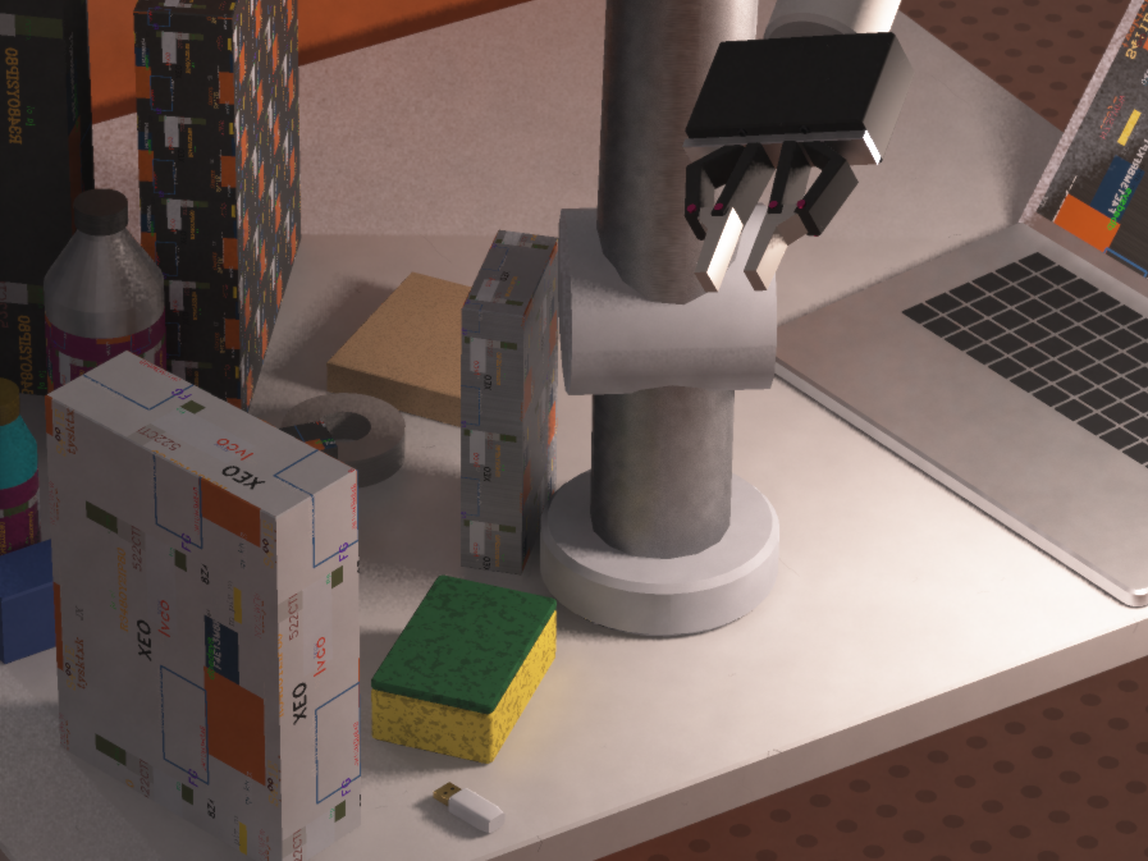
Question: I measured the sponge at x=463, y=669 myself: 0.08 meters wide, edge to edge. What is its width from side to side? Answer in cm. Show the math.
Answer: Real size ≈ 8.0 cm (your figure)
There's nothing to calculate: the width is 8.0 cm.
